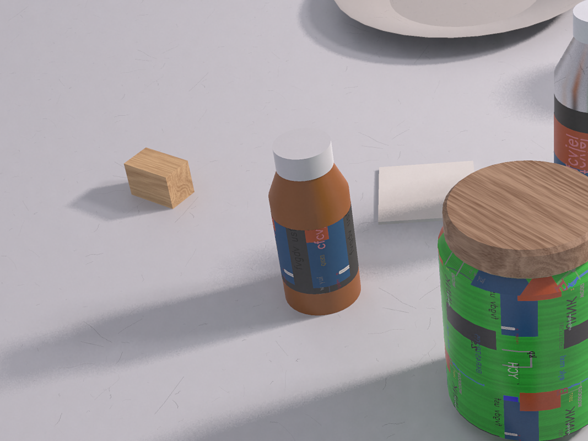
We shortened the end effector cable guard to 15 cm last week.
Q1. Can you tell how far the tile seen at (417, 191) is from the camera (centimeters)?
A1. 70.7 cm

